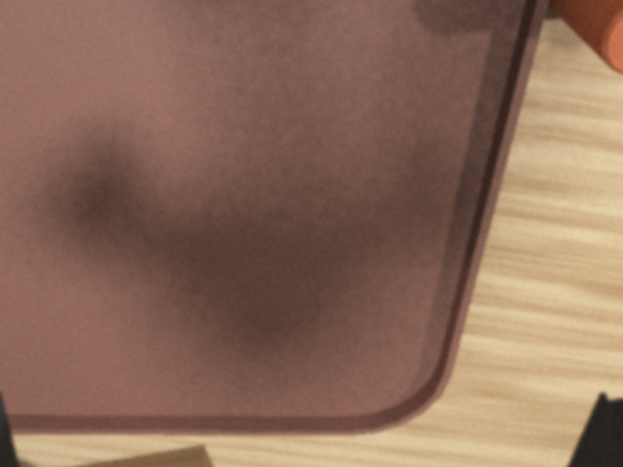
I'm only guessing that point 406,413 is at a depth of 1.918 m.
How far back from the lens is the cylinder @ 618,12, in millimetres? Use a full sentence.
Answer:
Measured from the camera, the cylinder @ 618,12 is 197 millimeters away.
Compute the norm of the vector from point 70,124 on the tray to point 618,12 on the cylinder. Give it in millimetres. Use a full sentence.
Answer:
The vector from point 70,124 on the tray to point 618,12 on the cylinder has a length of 165 millimeters.
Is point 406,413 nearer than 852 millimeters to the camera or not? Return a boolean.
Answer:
true
